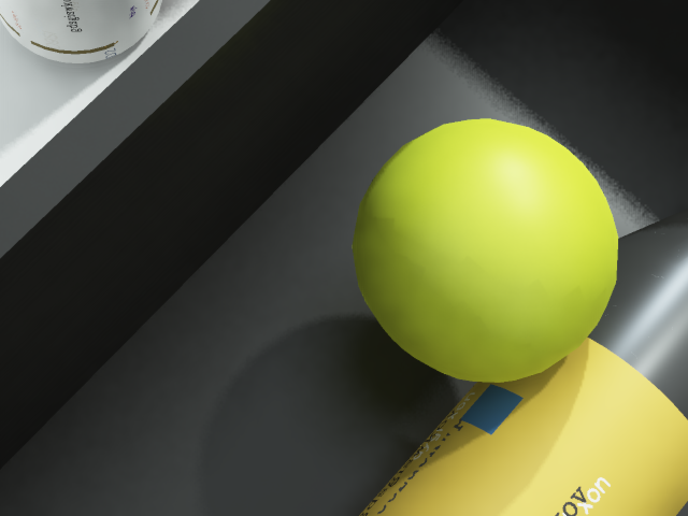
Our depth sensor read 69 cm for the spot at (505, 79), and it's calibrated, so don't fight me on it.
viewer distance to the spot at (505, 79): 69 cm
